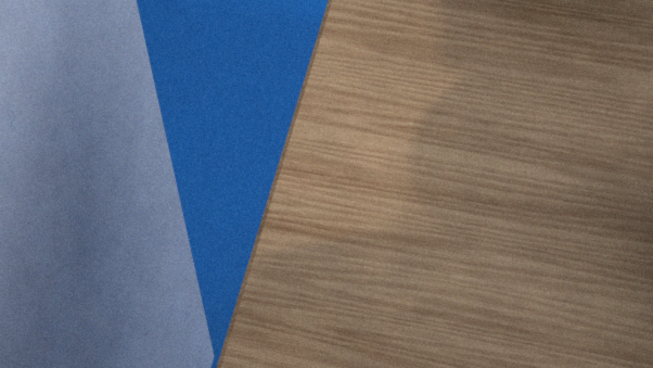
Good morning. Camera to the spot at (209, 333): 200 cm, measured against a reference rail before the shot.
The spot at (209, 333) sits 200 cm from the camera.
